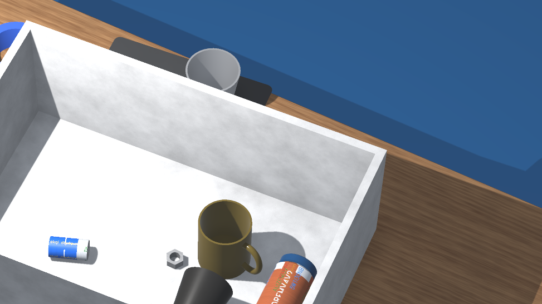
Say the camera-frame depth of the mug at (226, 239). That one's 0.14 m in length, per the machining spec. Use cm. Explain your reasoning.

True size = 14.0 cm (your figure)
Edges: (219, 200), (233, 278)
Size in the image = √((233 - 219)² + (278 - 200)²) = 79 px
Focal length ≈ 2180 px
Distance from the camera = focal length · true size / size in the image = 2180 · 14.0 / 79 = 386.3 cm
